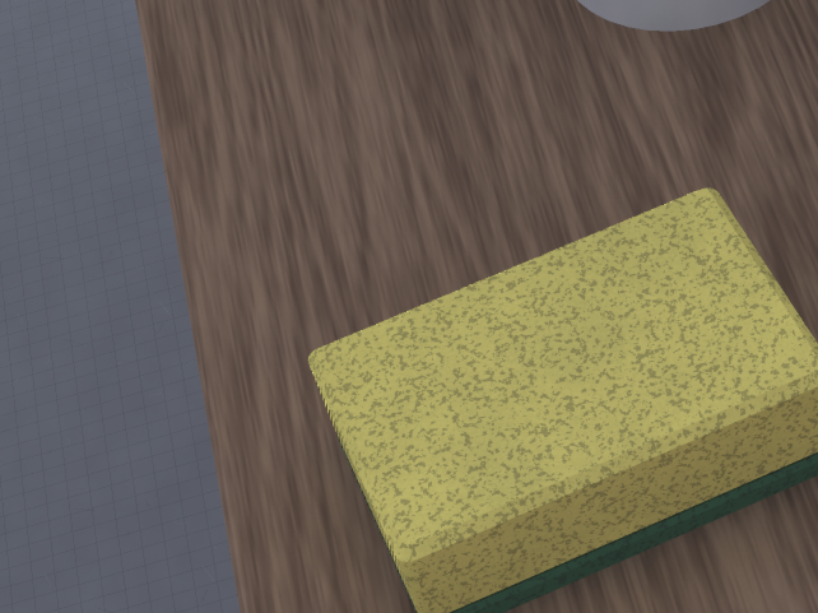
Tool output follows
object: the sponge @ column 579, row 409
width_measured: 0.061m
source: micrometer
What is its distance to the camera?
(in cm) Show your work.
Real span = 6.1 cm (from the question)
Edge pixels: (524, 263), (649, 548)
Apparent span = sqrt((649 - 524)^2 + (548 - 263)^2) = 311 px
Focal length: about 2360 px
Depth = focal length * real span / apparent span = 2360 * 6.1 / 311 = 46.3 cm
